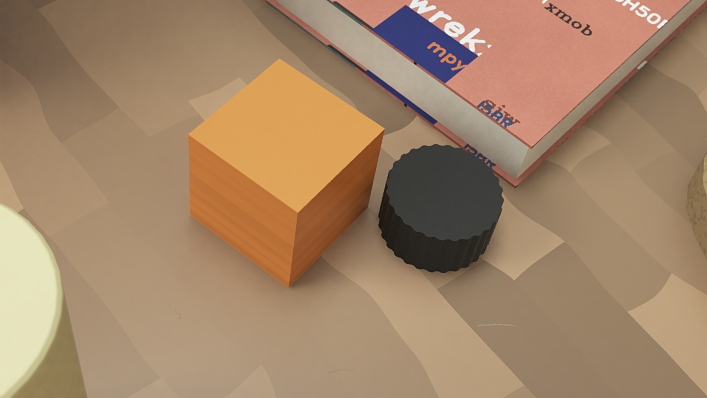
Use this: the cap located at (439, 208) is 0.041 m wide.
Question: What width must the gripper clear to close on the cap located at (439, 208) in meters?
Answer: 0.041

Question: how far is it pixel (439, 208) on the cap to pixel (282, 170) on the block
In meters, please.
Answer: 0.062

